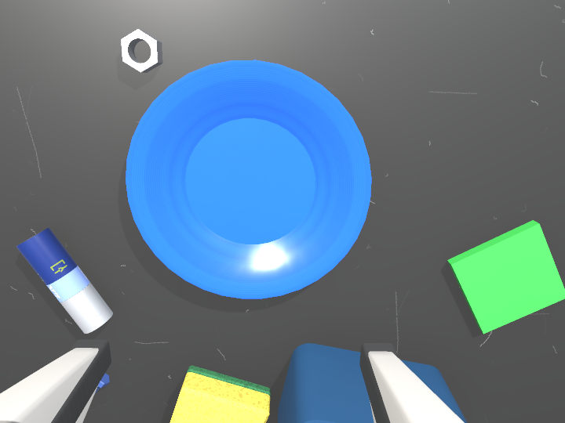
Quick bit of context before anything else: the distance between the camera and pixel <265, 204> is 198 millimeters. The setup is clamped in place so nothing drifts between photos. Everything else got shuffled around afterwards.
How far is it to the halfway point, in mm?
Going by the figure you gave, it's 99 millimeters.

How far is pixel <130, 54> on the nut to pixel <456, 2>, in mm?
It comes to 139 millimeters.

